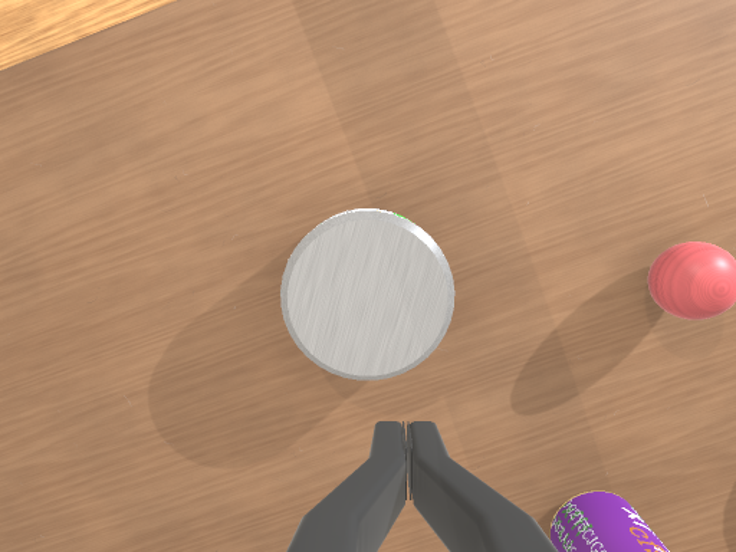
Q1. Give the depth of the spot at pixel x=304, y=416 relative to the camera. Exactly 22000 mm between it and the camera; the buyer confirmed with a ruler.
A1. It looks closer to 273 mm, so I'd double-check that 22000 mm.

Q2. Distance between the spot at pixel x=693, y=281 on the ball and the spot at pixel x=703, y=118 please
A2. 89 mm

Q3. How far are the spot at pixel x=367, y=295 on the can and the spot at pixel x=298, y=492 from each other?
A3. 140 mm

